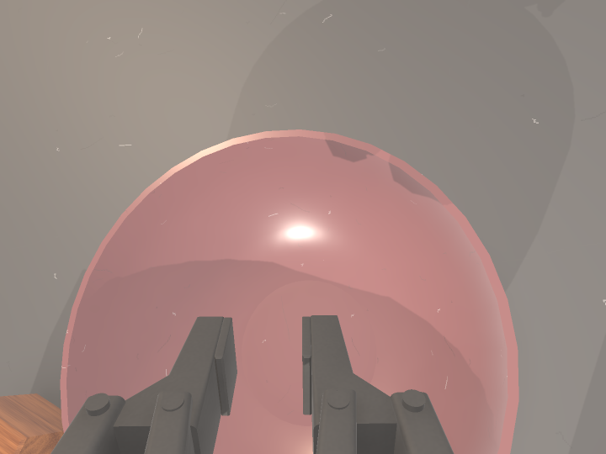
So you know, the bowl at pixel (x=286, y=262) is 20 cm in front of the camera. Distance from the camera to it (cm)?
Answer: 20
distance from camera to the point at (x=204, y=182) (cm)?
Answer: 17.7
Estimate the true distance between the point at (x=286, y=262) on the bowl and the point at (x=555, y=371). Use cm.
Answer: 11.2
